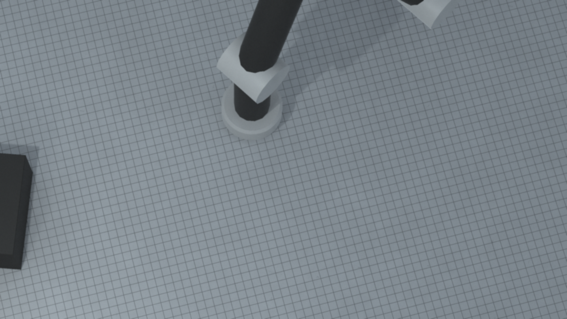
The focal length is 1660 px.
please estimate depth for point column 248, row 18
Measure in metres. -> 2.37
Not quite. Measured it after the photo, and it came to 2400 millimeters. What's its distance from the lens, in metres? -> 2.4
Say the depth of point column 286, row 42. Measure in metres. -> 2.39
